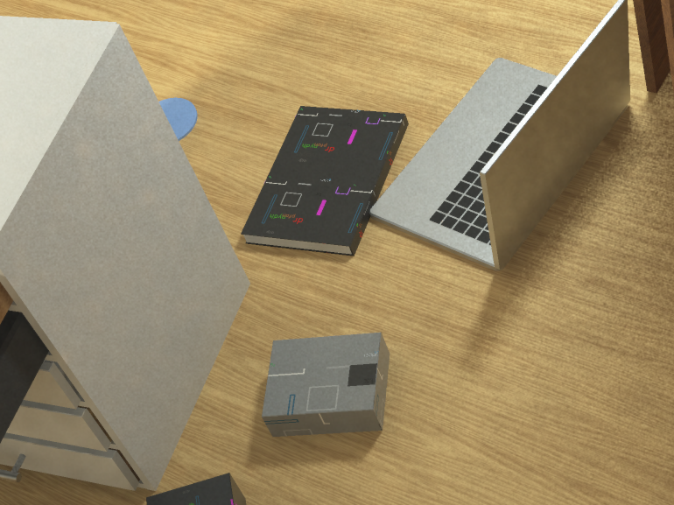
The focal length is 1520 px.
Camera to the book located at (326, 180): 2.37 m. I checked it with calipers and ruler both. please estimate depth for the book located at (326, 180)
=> 2.37 m
